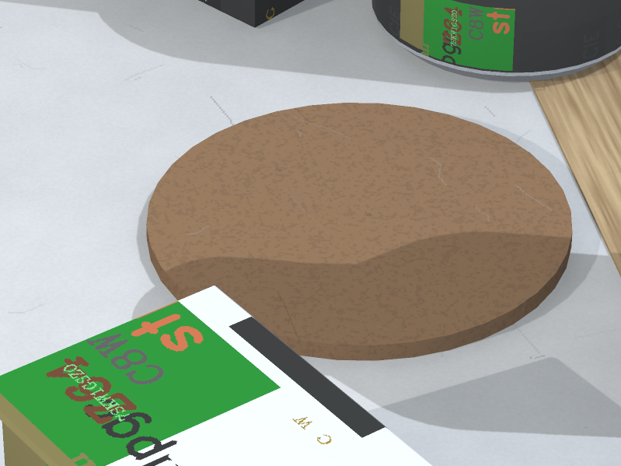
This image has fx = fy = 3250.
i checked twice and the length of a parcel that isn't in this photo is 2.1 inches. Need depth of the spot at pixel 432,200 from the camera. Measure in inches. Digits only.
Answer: 28.2
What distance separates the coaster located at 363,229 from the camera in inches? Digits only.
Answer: 27.8
